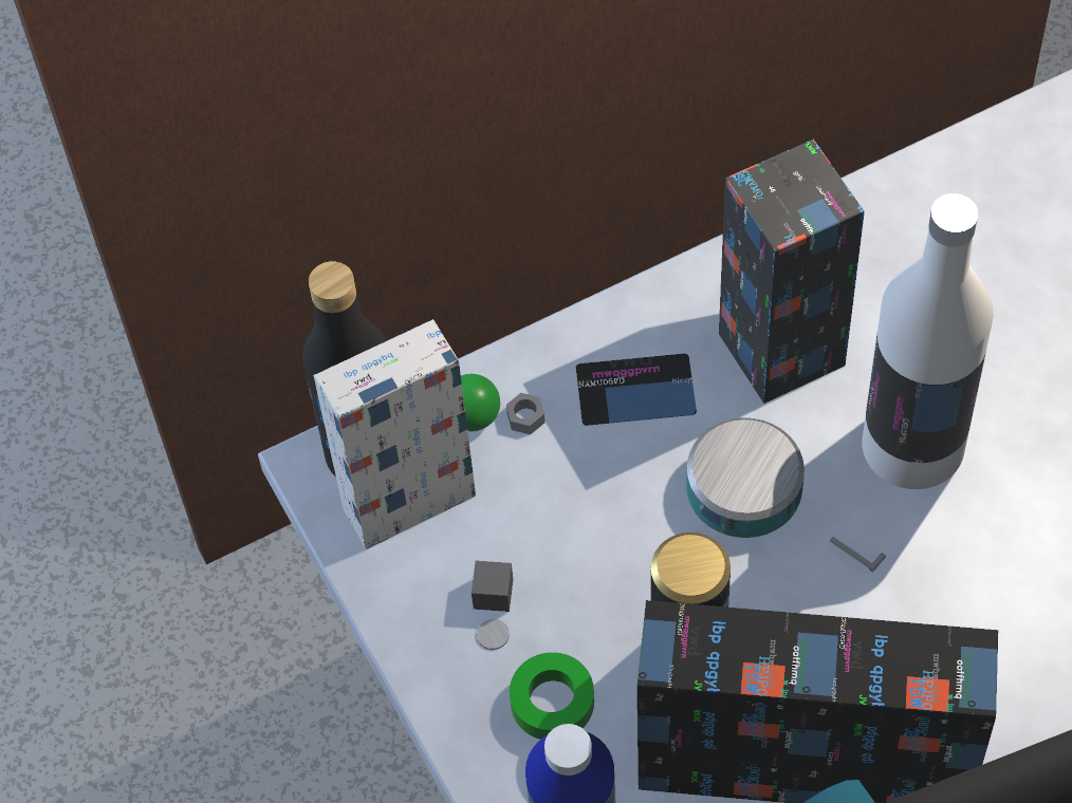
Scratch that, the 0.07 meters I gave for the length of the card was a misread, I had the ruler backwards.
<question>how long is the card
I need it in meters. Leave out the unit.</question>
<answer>0.09</answer>
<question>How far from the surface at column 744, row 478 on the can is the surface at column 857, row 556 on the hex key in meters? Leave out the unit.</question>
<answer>0.1</answer>
